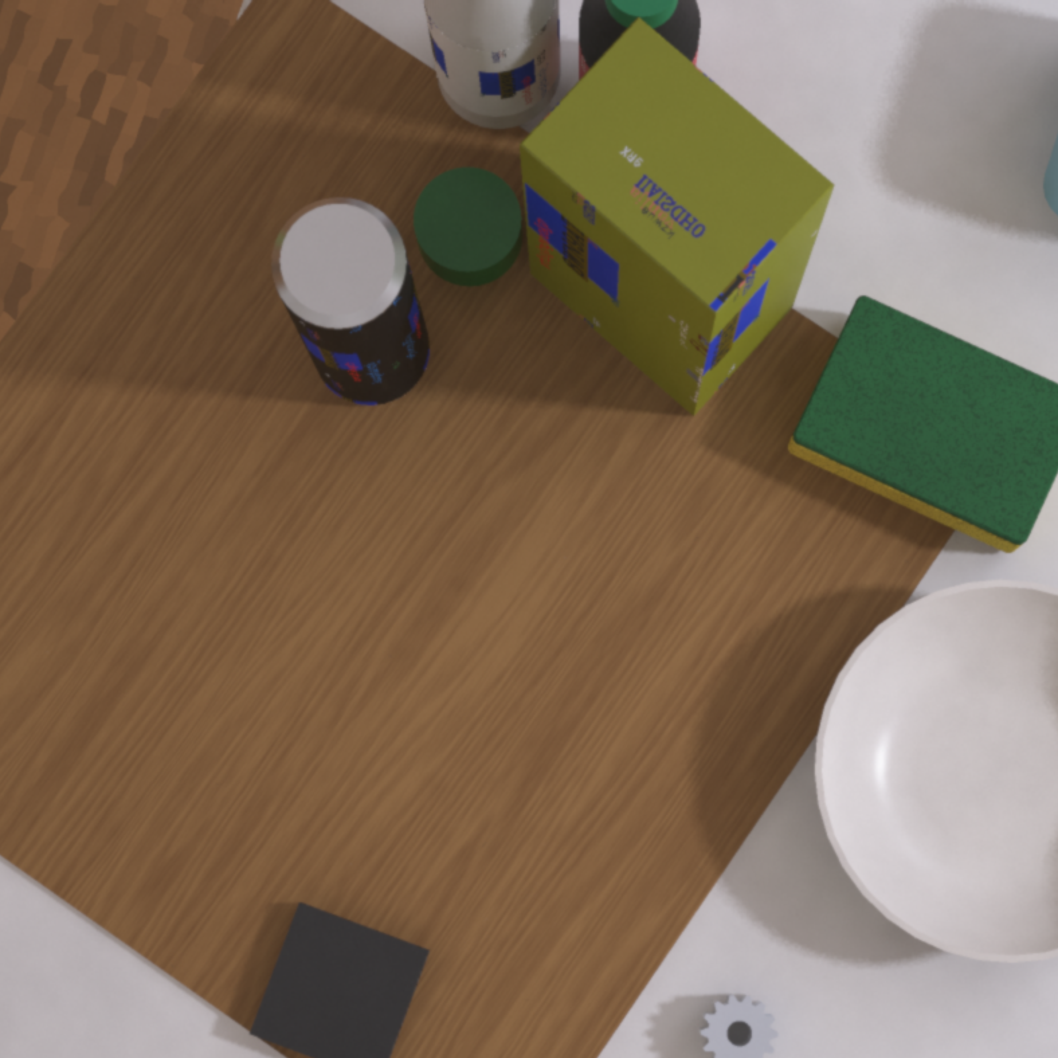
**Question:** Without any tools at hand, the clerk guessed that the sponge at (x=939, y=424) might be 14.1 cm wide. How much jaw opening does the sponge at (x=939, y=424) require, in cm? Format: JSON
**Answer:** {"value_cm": 7.7}

